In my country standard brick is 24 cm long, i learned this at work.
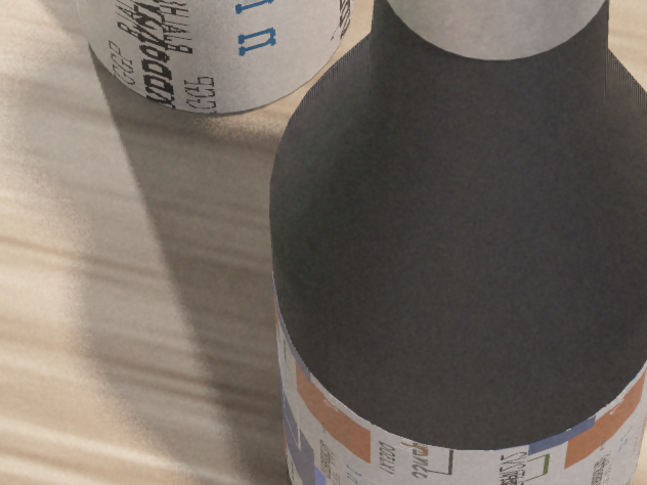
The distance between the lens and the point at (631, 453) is 55.5 cm.
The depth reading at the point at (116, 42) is 64 cm.
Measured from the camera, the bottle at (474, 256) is 46.7 cm away.
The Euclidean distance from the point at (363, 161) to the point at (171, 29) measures 16.1 cm.
